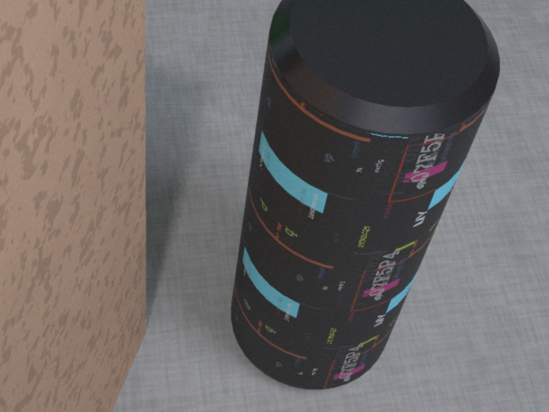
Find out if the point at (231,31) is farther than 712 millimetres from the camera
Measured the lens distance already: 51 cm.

no

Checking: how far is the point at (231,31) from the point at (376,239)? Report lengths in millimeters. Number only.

241

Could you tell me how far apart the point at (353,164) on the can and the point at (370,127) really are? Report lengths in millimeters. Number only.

16

